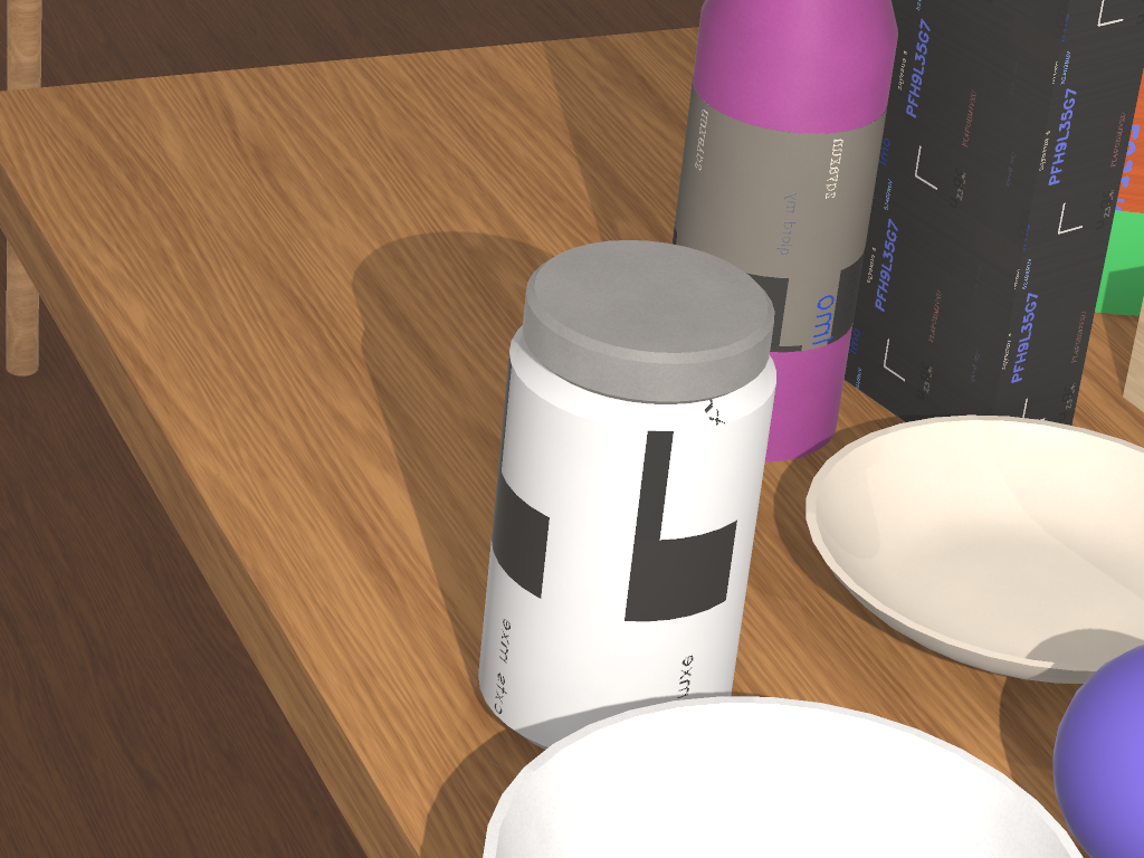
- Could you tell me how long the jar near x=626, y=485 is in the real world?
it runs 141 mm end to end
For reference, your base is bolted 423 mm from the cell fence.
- 141 mm
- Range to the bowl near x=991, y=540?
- 1088 mm
